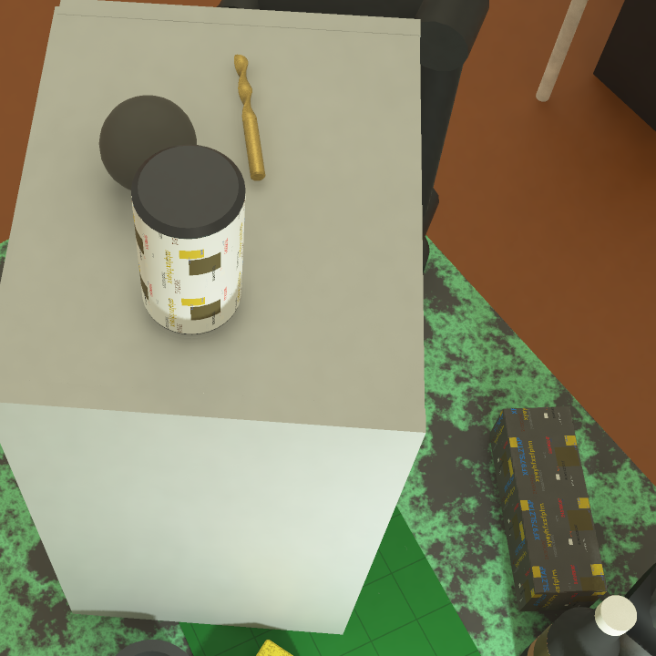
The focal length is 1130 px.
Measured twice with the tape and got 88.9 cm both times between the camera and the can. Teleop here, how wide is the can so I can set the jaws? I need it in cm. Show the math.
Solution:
Distance from the camera: about 88.9 cm (from the question)
Edge pixels: (136, 239), (242, 239)
Apparent size = 242 - 136 = 106 px
True size = distance from the camera * apparent size / focal length = 88.9 * 106 / 1130 = 8.3 cm
